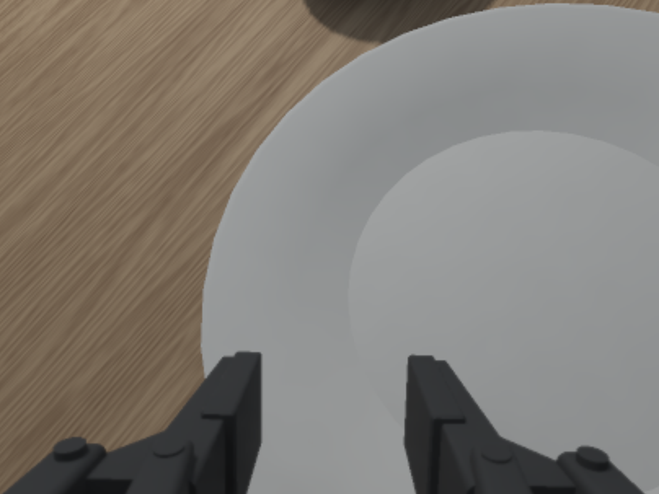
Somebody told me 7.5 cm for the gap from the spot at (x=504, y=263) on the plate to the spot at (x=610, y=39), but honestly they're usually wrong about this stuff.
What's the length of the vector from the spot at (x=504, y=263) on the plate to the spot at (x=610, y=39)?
about 10.4 cm
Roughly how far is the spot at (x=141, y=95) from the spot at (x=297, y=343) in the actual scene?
about 17.1 cm
